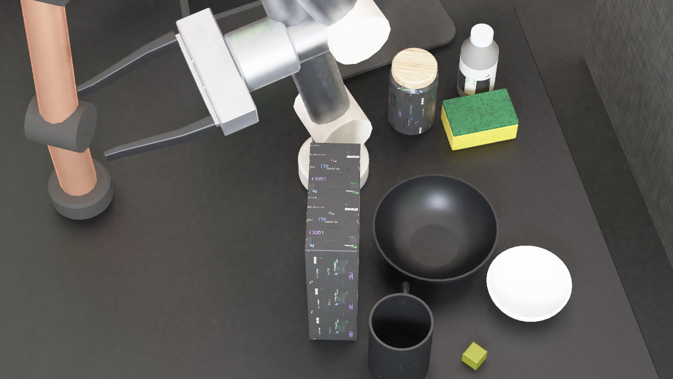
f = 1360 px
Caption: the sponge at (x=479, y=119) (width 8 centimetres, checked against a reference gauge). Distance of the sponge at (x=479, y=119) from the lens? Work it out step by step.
Actual size = 8.0 cm (your figure)
Endpoints: (474, 94), (484, 144)
Size in the image = √((484 - 474)² + (144 - 94)²) = 51 px
Depth = focal length × actual size / size in the image = 1360 × 8.0 / 51 = 213.3 cm
